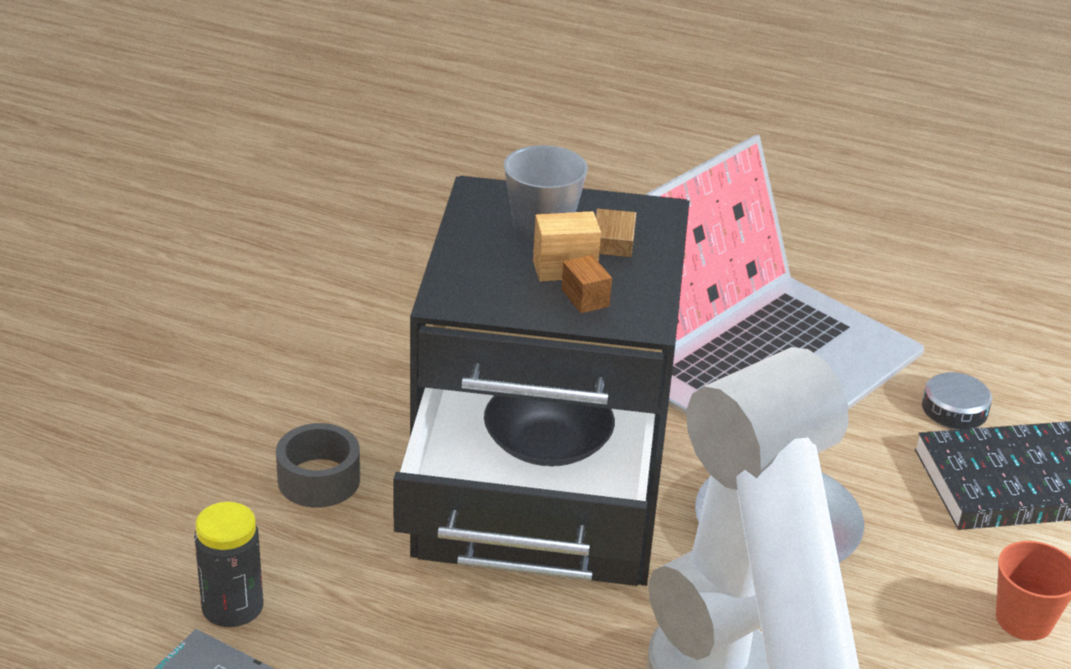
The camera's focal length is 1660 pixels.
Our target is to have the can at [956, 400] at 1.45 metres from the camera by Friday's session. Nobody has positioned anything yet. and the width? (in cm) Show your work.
Depth ≈ 212.0 cm
Edge pixels: (923, 392), (989, 409)
Span in pixels = √((989 - 923)² + (409 - 392)²) = 68 px
True span = depth × span in pixels / focal length = 212.0 × 68 / 1660 = 8.7 cm
